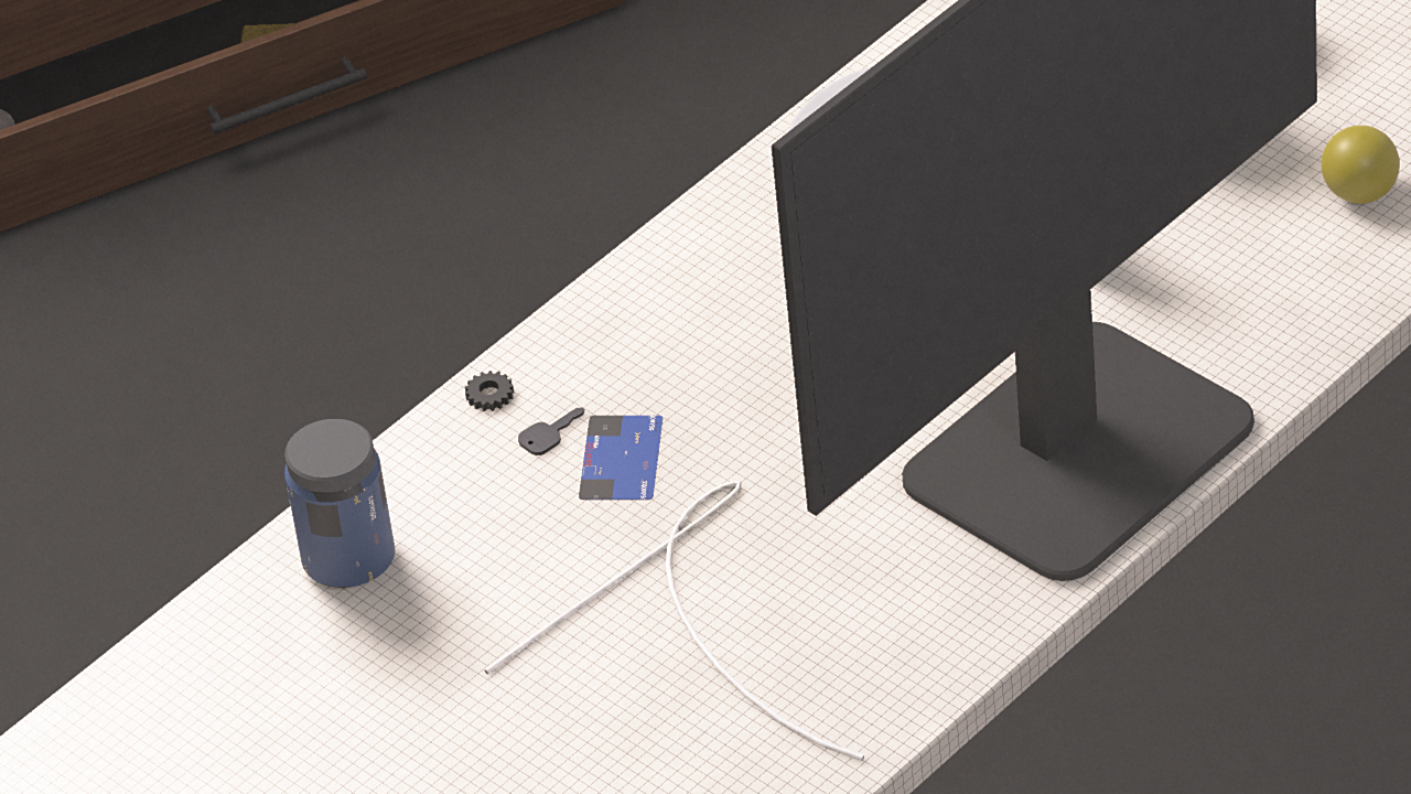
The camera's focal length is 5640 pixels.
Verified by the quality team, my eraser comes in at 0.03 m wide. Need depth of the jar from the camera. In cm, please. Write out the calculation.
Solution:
Actual size ≈ 6.7 cm
Edges: (291, 511), (385, 494)
Size in pixels = √((385 − 291)² + (511 − 494)²) = 96 px
Distance from the camera = focal length × actual size / size in pixels = 5640 × 6.7 / 96 = 393.6 cm
